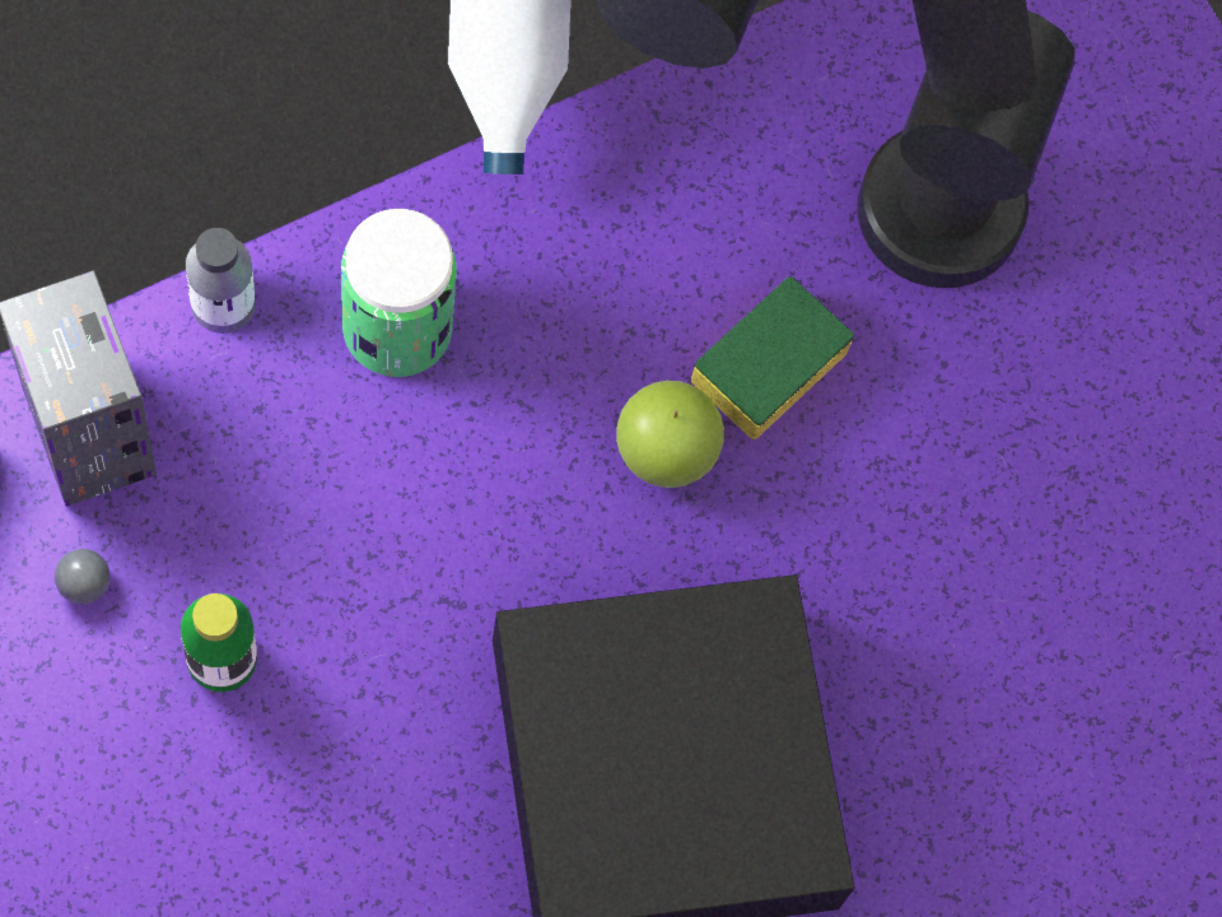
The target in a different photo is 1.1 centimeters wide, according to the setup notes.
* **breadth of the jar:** 8 centimeters
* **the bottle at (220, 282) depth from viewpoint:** 213 centimeters
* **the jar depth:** 208 centimeters
